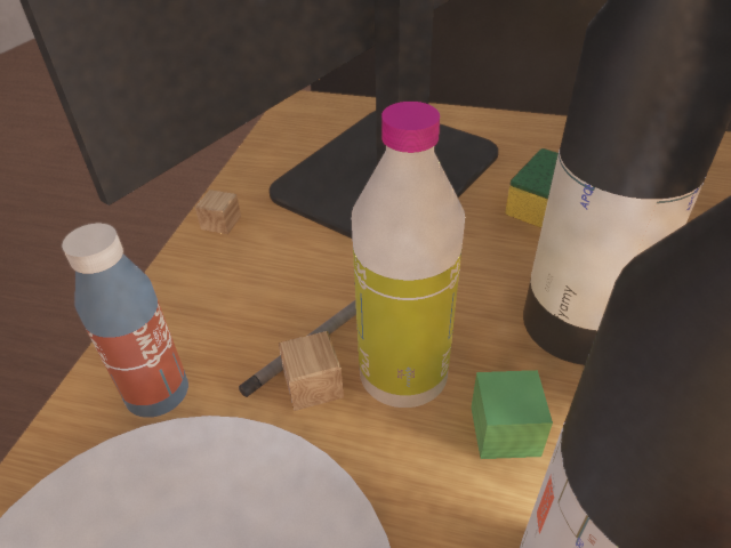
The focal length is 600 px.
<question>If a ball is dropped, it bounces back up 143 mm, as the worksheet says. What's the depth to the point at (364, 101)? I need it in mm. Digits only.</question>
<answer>771</answer>
